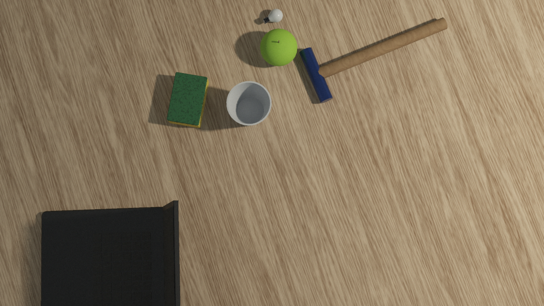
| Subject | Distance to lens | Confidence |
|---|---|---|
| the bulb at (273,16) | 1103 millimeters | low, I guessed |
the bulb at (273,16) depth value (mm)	1246
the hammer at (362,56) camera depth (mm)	1235
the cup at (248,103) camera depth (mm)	1246
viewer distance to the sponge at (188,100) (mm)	1215
